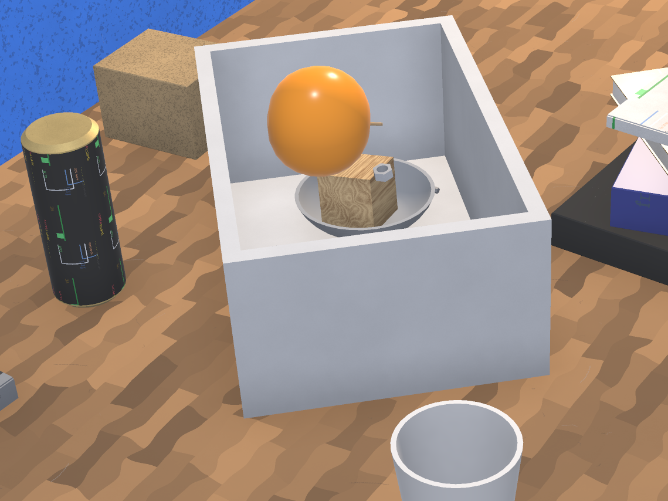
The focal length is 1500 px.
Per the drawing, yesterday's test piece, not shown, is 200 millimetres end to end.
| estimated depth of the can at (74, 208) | 1020 millimetres |
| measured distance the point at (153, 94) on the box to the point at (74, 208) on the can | 225 millimetres |
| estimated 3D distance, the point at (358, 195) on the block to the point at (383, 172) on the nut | 27 millimetres |
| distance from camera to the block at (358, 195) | 1085 millimetres |
